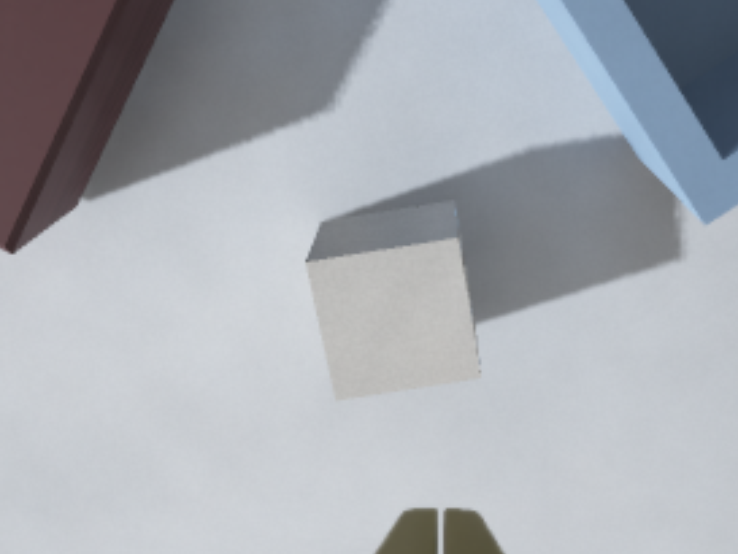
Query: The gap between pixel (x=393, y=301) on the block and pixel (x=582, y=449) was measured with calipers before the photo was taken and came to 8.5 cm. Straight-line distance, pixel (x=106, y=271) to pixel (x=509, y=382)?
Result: 11.2 cm.
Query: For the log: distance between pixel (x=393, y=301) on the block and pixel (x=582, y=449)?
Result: 8.5 cm.
